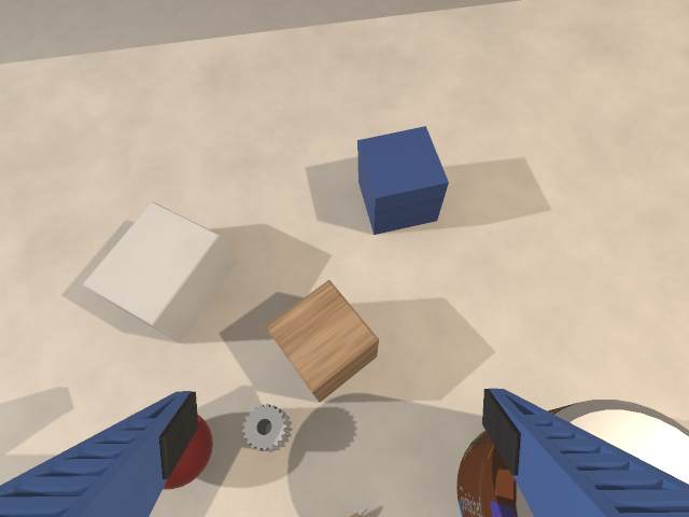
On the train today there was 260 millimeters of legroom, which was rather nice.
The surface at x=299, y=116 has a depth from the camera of 357 millimeters.
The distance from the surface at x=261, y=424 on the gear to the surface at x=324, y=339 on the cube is 63 millimeters.
